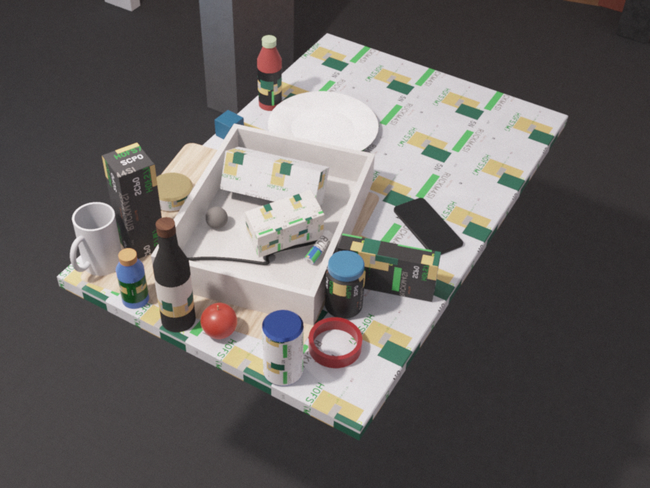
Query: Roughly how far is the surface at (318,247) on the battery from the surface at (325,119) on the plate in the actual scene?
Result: 0.42 m
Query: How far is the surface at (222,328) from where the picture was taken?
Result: 1.5 m
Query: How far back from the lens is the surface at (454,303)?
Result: 2.64 m
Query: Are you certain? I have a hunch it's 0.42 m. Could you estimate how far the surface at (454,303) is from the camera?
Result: 2.64 m
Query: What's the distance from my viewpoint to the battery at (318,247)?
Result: 1.65 m
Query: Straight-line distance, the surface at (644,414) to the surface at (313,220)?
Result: 1.26 m
